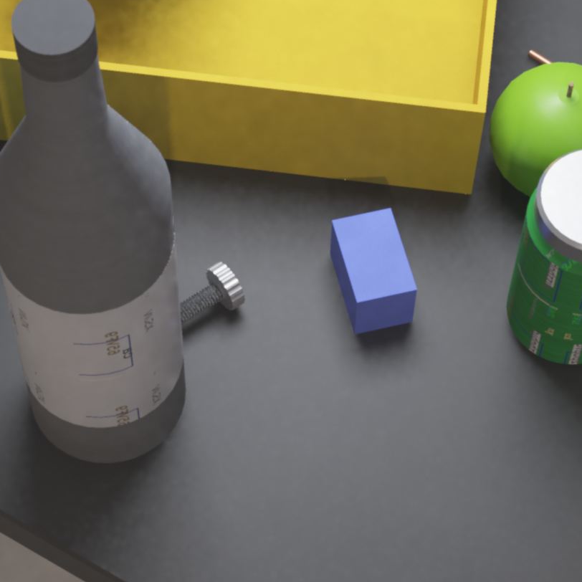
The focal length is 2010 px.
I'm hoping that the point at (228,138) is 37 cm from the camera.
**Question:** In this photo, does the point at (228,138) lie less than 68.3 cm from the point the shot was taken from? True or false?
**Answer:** False

